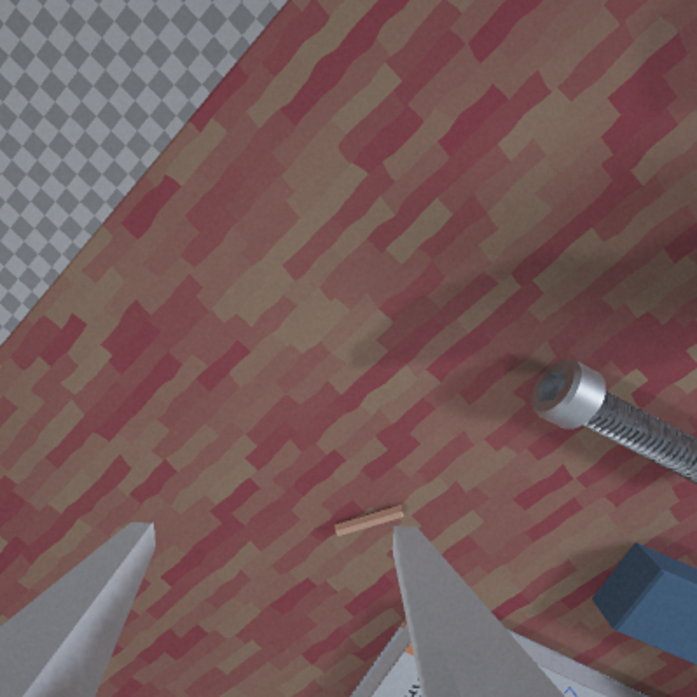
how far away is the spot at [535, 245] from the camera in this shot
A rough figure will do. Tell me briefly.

Looks like 22 cm.

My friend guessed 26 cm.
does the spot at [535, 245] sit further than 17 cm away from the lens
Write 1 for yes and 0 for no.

1

